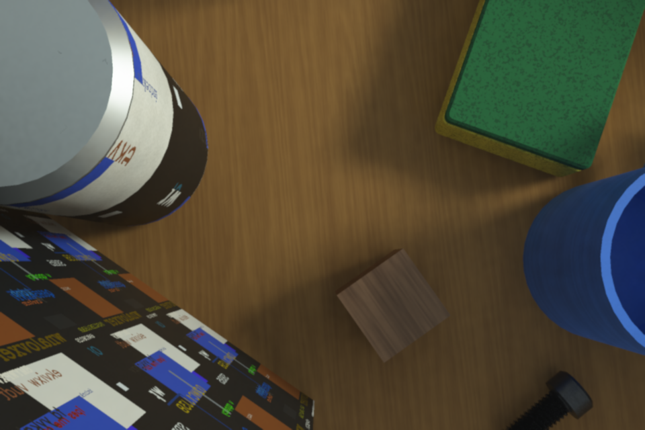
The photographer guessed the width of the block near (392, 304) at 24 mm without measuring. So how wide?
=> roughly 31 mm
